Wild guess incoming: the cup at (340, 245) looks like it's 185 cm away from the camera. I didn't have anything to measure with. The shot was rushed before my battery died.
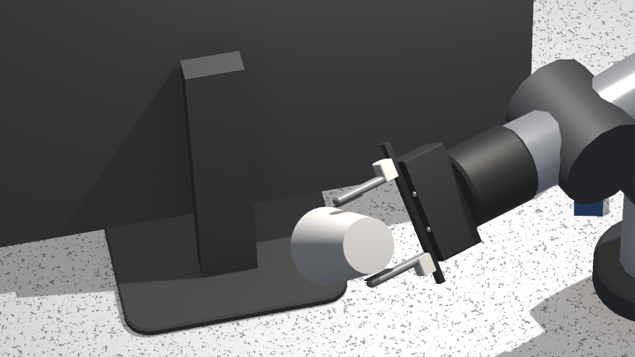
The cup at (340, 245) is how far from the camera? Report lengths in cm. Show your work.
Real span ≈ 6.2 cm
Opposite edges: (342, 210), (342, 282)
Apparent span = 282 − 210 = 72 px
Focal length ≈ 3030 px
Distance from the camera = focal length × real span ÷ apparent span = 3030 × 6.2 ÷ 72 = 260.9 cm
